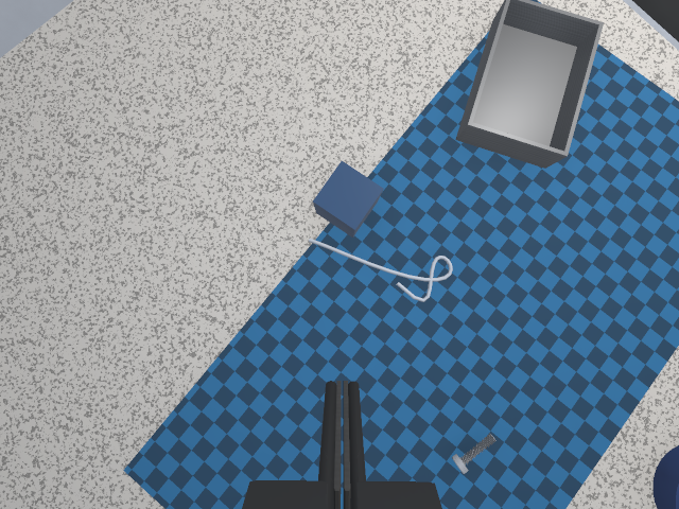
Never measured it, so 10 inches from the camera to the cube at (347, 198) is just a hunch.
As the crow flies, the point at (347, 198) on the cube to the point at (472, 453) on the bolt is 10.2 inches.
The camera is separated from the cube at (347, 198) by 10.4 inches.
